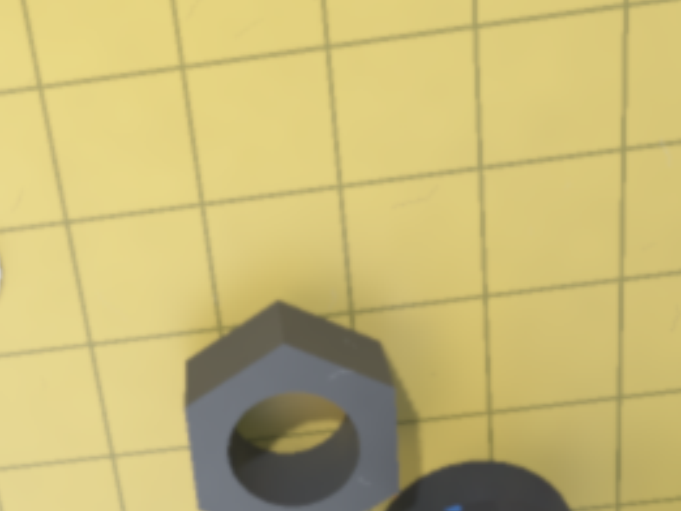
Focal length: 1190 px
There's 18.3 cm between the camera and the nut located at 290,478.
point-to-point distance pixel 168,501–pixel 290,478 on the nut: 2.3 cm.
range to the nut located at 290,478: 18.3 cm.
